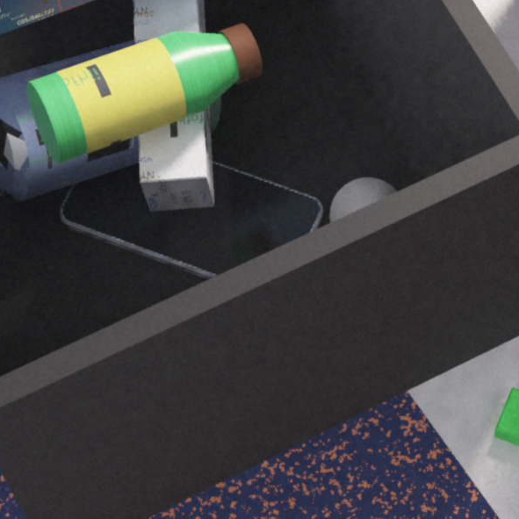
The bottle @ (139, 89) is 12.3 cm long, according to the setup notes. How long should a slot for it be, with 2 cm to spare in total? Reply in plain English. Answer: Going by the figure you gave, it's 14.3 cm.
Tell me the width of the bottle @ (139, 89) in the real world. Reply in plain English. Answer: Measured across, the bottle @ (139, 89) comes to 4.4 cm.
